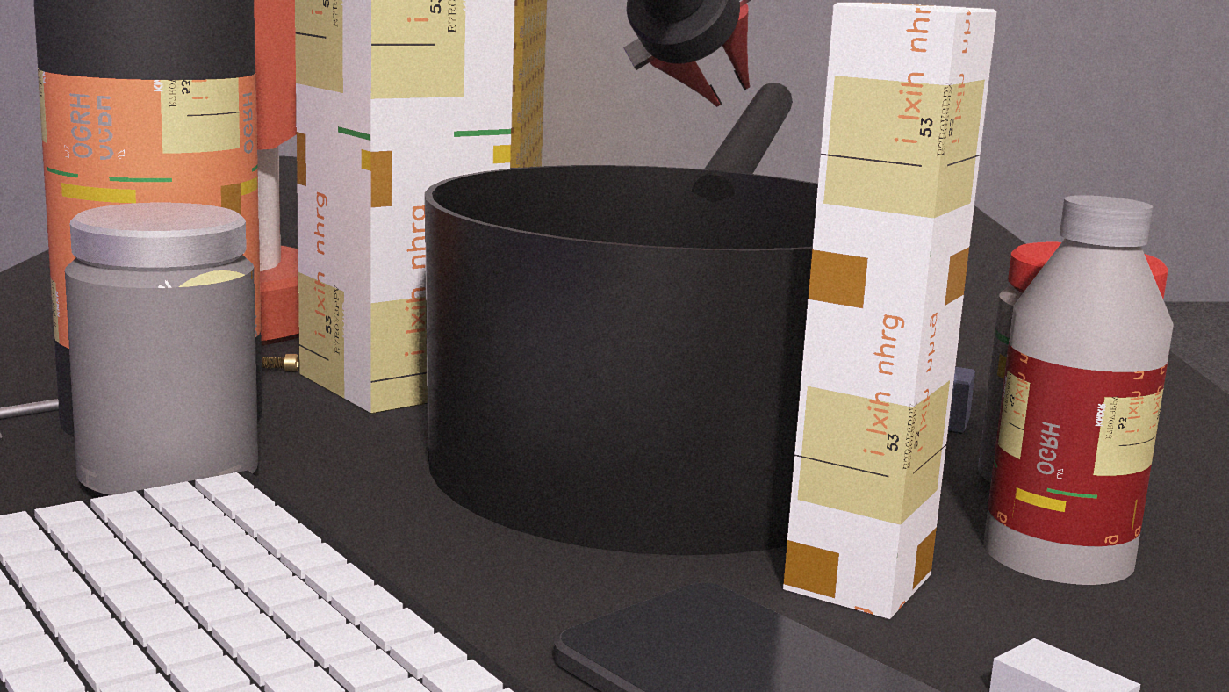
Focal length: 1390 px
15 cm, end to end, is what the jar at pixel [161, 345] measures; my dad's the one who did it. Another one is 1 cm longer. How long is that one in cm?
Going by the figure you gave, it's 16 cm.
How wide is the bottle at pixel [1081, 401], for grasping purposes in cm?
In reality, the bottle at pixel [1081, 401] is 7.3 cm wide.
